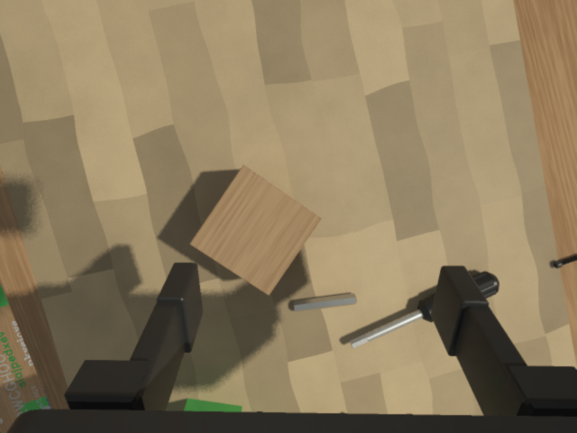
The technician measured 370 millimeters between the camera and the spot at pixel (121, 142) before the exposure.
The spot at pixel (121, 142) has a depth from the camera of 370 millimeters.
